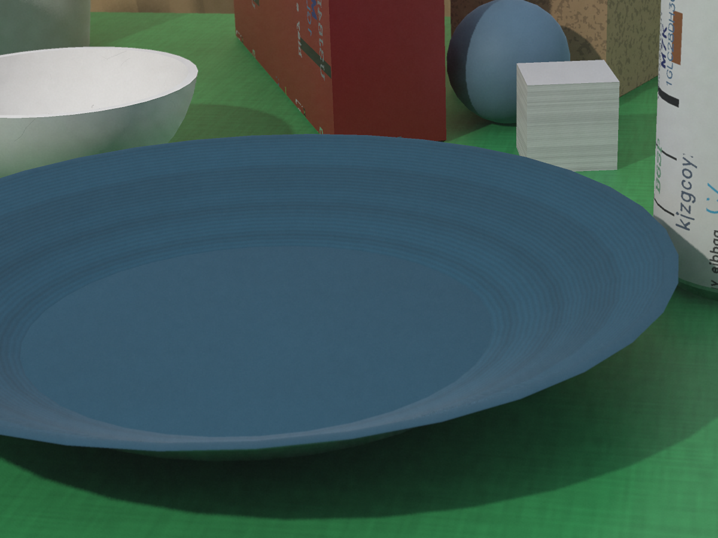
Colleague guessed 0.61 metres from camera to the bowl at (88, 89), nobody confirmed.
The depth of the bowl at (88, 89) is 0.529 metres.
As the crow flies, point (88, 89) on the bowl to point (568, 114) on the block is 0.166 metres.
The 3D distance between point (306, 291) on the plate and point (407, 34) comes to 0.144 metres.
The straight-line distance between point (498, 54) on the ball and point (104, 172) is 0.149 metres.
